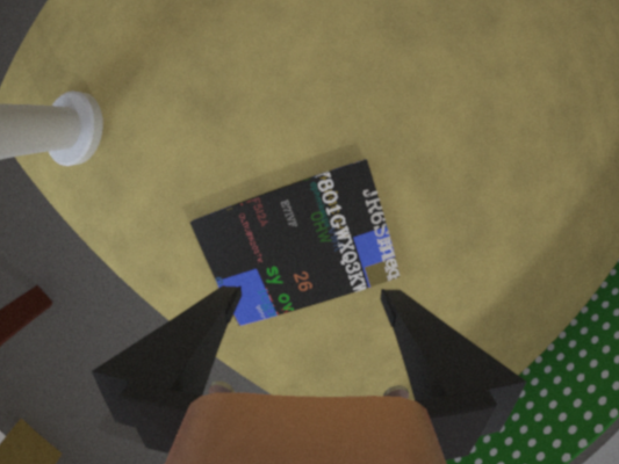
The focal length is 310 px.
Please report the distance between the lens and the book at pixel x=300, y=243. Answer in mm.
318
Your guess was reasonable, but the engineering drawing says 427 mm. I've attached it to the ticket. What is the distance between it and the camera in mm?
427
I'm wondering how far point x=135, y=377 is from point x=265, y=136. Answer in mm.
362
